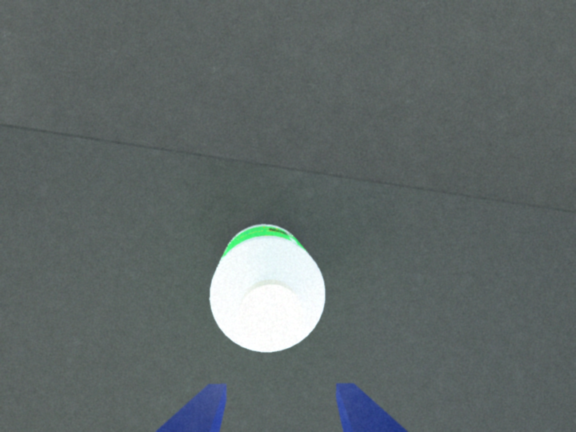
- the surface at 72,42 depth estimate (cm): 100.8
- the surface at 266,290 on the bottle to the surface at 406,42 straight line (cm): 102.4
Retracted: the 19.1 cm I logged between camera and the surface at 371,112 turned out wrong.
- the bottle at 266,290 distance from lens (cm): 20.1
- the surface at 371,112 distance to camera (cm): 107.2
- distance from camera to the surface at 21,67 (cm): 100.3
